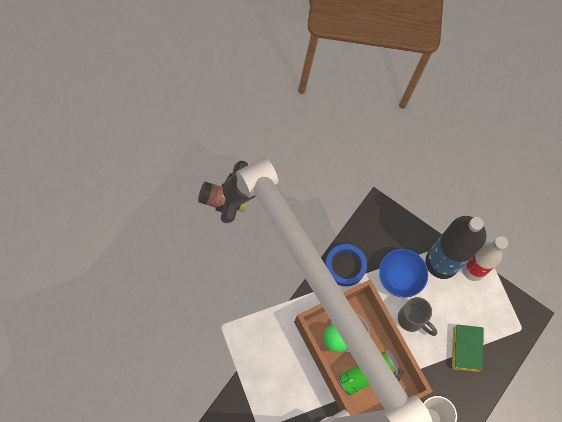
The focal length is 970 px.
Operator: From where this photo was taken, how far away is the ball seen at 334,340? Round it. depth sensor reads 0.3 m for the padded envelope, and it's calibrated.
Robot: ~2.3 m
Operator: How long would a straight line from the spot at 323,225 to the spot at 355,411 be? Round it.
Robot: ~1.2 m
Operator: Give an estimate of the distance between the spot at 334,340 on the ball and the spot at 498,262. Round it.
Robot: ~0.4 m
